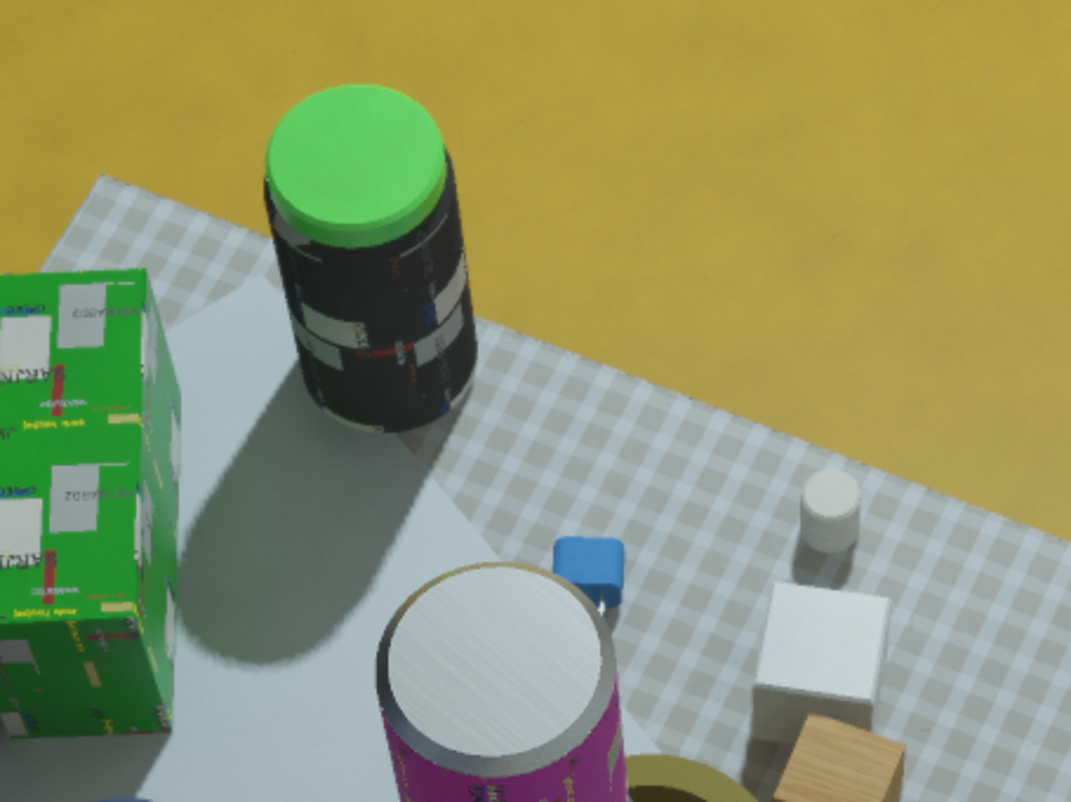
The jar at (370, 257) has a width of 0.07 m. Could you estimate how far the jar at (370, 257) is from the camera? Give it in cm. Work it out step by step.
Physical size ≈ 7.0 cm (as stated)
Edges: (281, 276), (461, 240)
Apparent size = √((461 − 281)² + (276 − 240)²) = 184 px
Focal length ≈ 3590 px
Distance = focal length × physical size / apparent size = 3590 × 7.0 / 184 = 136.6 cm
